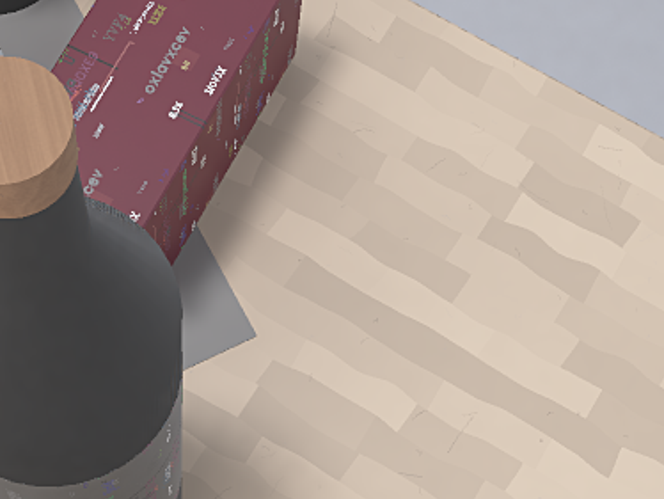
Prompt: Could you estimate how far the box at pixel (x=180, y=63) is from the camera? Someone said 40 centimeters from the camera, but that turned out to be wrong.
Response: Its depth is about 61.1 centimeters.

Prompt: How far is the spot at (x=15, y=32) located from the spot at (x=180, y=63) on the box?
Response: Around 11.9 centimeters, point to point.

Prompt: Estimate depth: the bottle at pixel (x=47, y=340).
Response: I'd estimate 40.9 centimeters.

